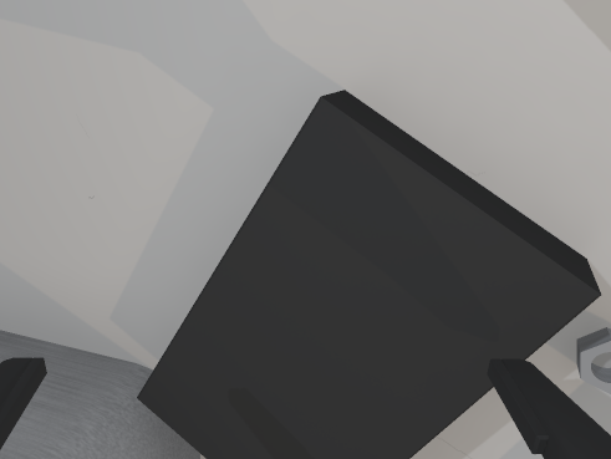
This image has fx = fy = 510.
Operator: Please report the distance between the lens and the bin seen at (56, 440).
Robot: 0.153 metres
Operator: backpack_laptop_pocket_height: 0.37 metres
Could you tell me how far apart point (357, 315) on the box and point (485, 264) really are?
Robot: 0.033 metres
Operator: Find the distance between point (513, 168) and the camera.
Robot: 0.126 metres
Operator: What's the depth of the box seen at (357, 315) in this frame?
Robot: 0.128 metres
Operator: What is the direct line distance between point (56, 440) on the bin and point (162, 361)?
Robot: 0.041 metres
